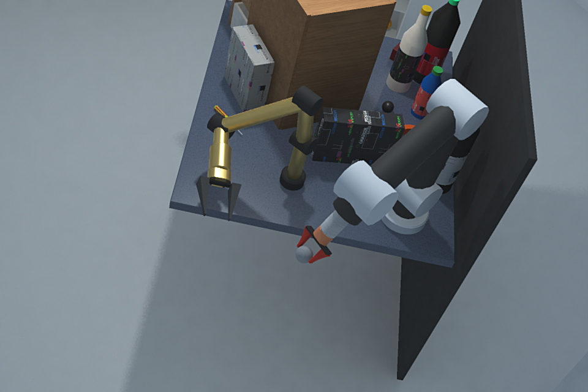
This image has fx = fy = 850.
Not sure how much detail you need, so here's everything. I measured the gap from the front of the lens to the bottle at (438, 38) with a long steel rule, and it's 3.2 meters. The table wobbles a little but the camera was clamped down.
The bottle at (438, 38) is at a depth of 3.2 meters.
